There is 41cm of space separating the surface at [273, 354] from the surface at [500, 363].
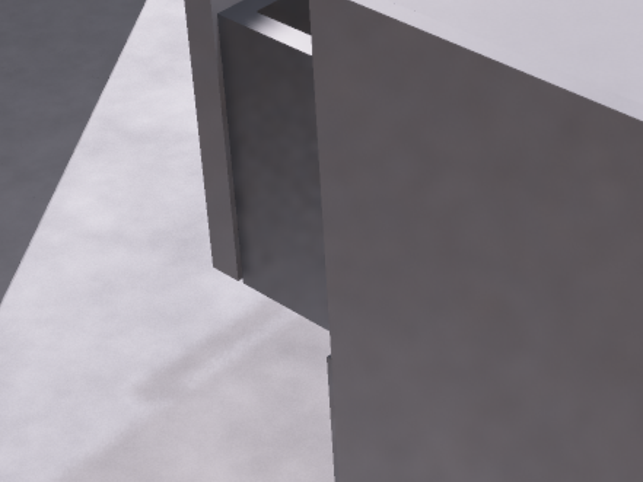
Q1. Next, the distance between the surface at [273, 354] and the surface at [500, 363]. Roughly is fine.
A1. I get 41cm.

